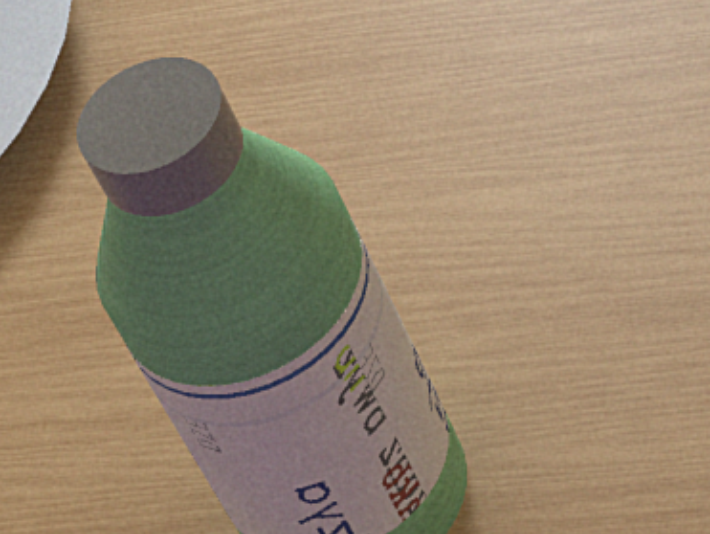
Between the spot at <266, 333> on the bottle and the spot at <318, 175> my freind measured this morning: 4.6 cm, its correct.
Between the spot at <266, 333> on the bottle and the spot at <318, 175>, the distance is 4.6 cm.
